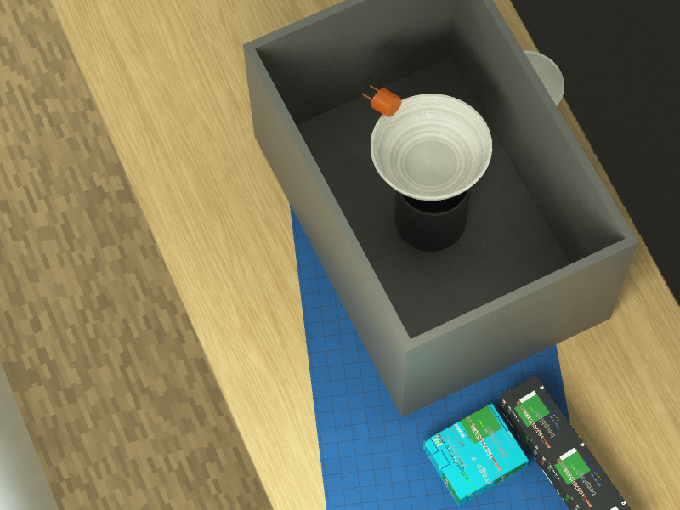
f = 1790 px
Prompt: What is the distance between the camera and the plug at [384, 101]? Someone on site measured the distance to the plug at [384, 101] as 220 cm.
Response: 220 cm

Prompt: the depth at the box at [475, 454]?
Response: Approximately 219 cm

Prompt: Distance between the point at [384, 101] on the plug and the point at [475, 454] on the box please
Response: Approximately 45 cm

